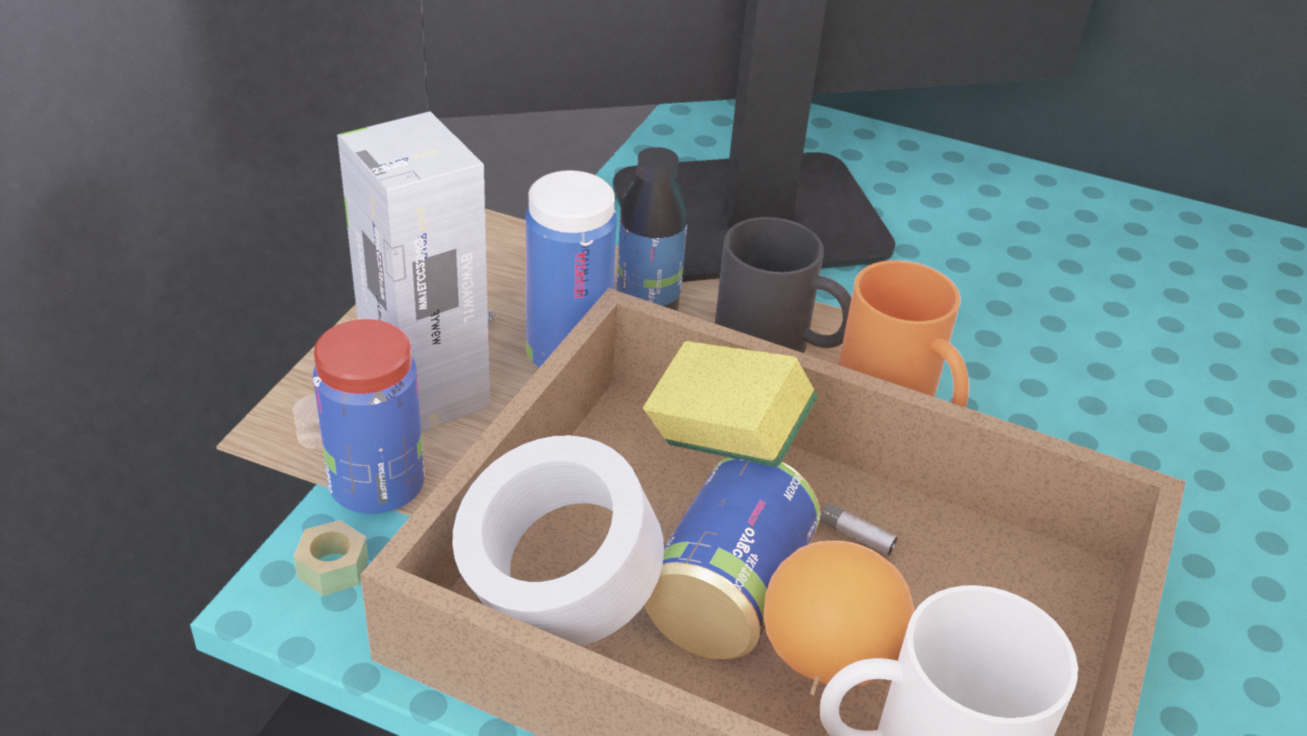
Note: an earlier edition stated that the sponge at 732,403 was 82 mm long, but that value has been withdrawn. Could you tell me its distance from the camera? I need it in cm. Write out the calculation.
True span ~ 9.5 cm
Opposite edges: (657, 385), (806, 416)
Span in the image = sqrt((806 - 657)**2 + (416 - 385)**2) = 152 px
Focal length ~ 1290 px
Distance from the camera = focal length * true span / span in the image = 1290 * 9.5 / 152 = 80.6 cm
